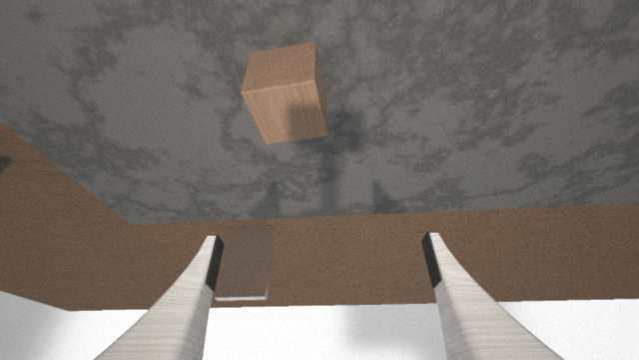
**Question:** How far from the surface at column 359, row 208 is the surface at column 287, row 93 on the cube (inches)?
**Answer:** roughly 9.9 inches

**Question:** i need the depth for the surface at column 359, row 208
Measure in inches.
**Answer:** roughly 16.2 inches

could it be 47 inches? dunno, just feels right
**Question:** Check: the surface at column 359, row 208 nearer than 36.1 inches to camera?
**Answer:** yep

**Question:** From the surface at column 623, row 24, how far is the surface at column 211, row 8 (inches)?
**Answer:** roughly 11.6 inches

